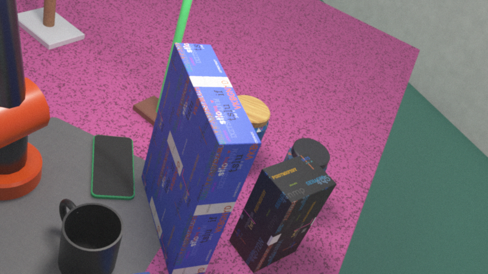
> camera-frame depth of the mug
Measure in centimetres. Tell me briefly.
Its depth is about 73.3 centimeters.
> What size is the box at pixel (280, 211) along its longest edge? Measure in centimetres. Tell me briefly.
Looks like 19.5 centimeters.
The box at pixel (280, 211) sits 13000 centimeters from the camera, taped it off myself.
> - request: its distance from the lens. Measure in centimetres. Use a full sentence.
Roughly 69.7 centimeters. The 13000 centimeters figure must have the wrong number or unit.
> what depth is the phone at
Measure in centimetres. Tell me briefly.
Depth: 84.3 centimeters.
